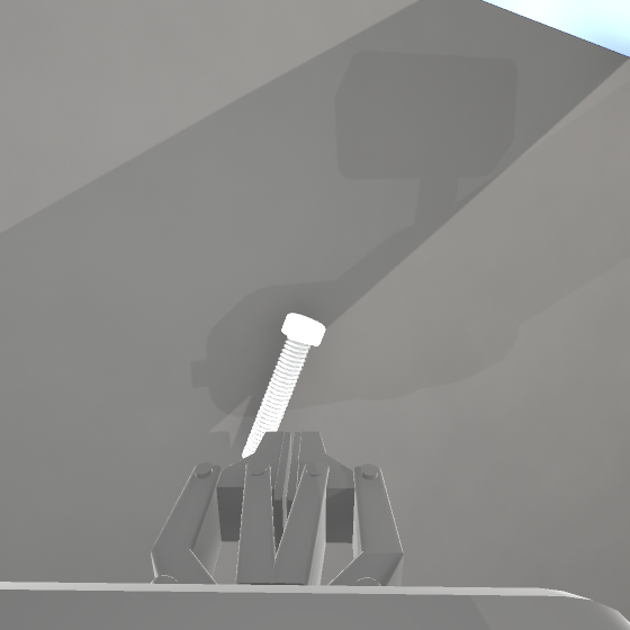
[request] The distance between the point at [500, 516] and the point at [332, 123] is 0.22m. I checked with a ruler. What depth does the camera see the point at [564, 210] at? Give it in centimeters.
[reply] 14.4
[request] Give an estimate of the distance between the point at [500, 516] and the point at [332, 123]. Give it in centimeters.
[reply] 22
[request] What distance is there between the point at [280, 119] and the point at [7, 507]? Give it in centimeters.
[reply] 16.6
